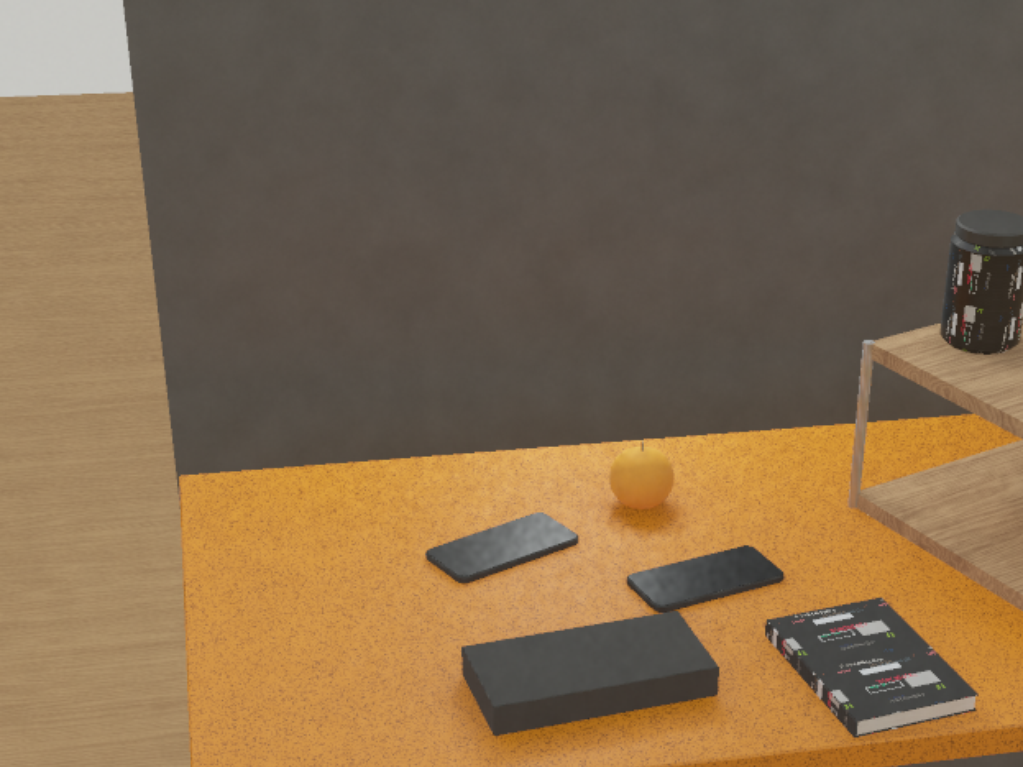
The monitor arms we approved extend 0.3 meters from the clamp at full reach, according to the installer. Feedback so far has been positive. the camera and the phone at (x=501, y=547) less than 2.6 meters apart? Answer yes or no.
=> Yes.
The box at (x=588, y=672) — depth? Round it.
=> 1.6 meters.
